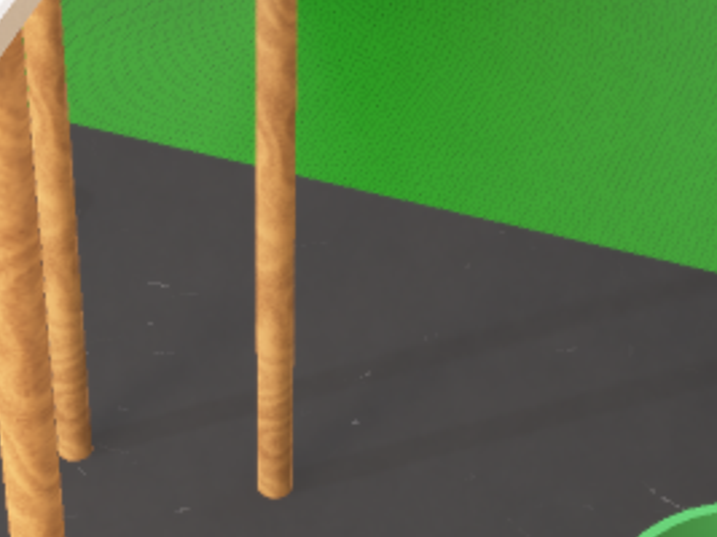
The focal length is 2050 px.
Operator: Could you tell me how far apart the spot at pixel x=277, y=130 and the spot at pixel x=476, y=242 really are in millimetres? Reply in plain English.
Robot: Just about 206 mm.
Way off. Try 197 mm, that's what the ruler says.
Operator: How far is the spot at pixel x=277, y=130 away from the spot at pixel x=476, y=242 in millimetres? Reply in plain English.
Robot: It's 197 mm.
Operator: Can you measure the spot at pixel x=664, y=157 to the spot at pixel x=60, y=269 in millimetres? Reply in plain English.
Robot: Straight line: 1699 mm.
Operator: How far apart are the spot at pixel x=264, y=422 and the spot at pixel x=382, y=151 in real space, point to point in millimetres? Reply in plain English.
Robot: I get 1633 mm.
